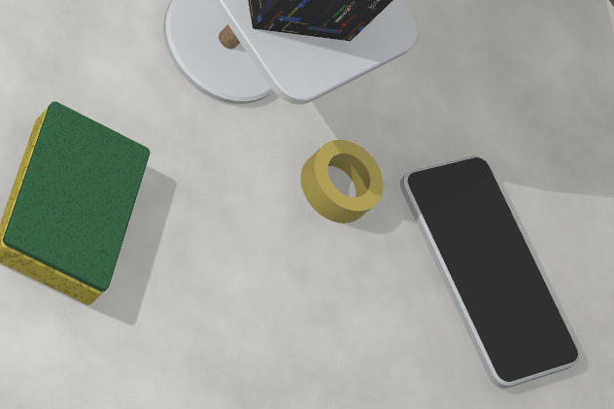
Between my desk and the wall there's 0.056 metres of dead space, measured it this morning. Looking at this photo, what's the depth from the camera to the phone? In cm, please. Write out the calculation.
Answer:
Actual size ≈ 15.8 cm
Edge pixels: (440, 164), (539, 377)
Apparent size = √((539 - 440)² + (377 - 164)²) = 235 px
Focal length ≈ 2500 px
Depth = focal length × actual size / apparent size = 2500 × 15.8 / 235 = 168.1 cm
